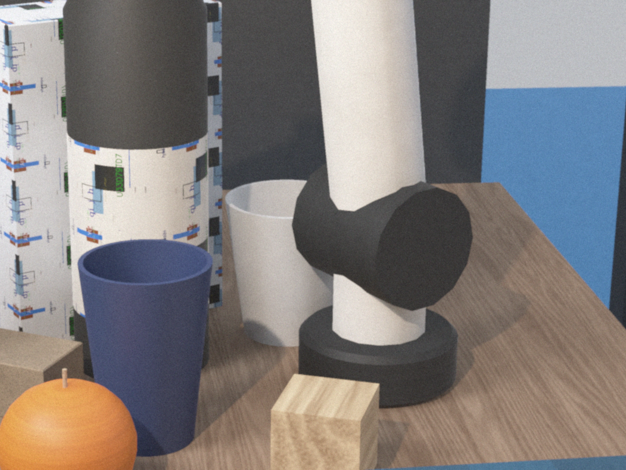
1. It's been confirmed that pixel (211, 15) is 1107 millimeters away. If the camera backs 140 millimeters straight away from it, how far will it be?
That comes to 1247 millimeters.
